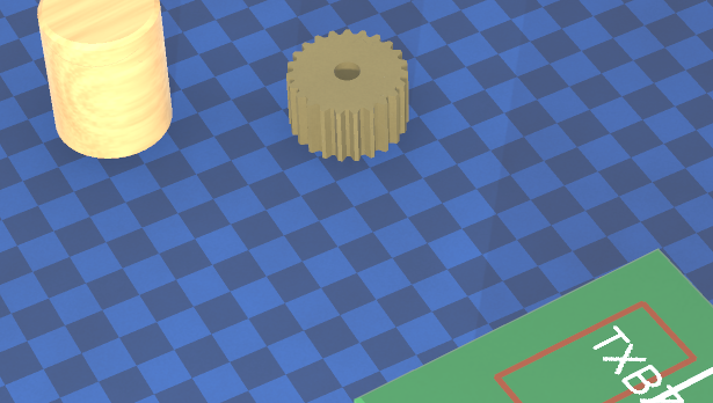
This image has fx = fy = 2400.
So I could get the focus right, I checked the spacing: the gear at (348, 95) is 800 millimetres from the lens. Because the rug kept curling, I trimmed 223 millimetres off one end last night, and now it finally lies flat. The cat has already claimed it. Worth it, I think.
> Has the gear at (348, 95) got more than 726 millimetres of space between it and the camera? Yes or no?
yes
